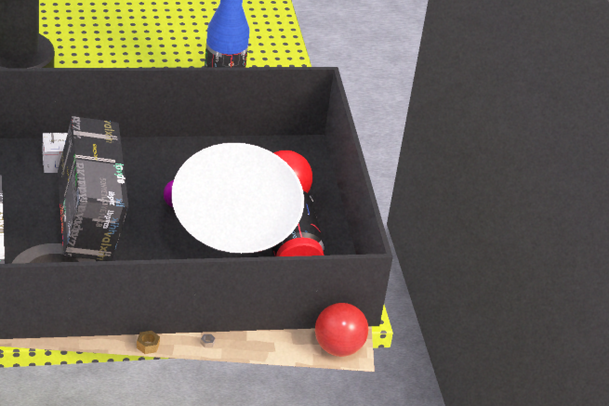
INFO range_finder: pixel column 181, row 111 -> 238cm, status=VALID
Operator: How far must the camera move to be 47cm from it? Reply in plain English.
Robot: That comes to 191cm.
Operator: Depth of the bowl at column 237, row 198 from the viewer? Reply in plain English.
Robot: The depth of the bowl at column 237, row 198 is 222cm.
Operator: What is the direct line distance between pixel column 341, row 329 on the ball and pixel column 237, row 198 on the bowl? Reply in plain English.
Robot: The distance from pixel column 341, row 329 on the ball to pixel column 237, row 198 on the bowl is 26cm.
